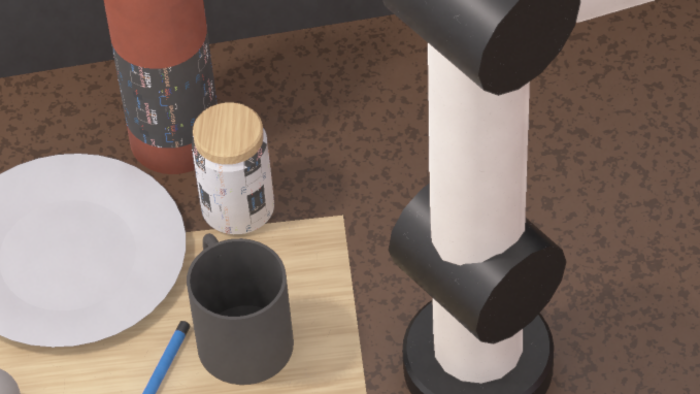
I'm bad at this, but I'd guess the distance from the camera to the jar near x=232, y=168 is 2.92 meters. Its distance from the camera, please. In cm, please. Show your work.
Actual span ≈ 6.8 cm
Edges: (195, 173), (269, 163)
Span in the image = √((269 − 195)² + (173 − 163)²) = 75 px
Focal length ≈ 2700 px
Depth = focal length × actual span / span in the image = 2700 × 6.8 / 75 = 244.8 cm
